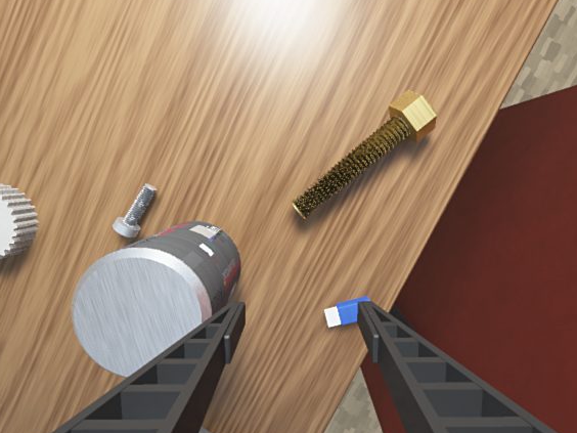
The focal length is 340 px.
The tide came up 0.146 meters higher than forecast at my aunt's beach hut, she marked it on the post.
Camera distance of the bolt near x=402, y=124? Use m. 0.248
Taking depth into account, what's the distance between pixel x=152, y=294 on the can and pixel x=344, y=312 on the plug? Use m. 0.16
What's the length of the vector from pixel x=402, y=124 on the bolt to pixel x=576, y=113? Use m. 0.689
